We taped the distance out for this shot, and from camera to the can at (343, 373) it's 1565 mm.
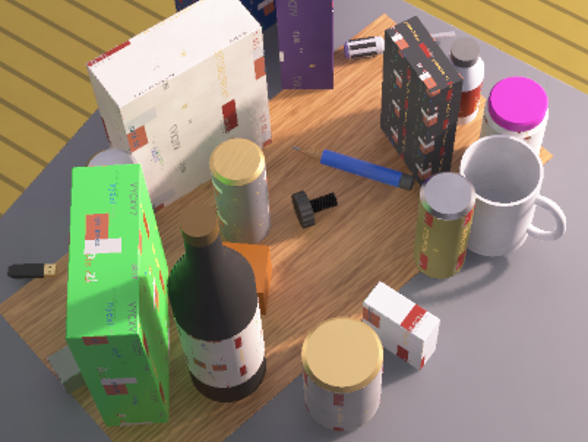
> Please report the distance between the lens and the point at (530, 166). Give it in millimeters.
1738
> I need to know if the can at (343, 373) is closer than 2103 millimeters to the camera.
Yep.
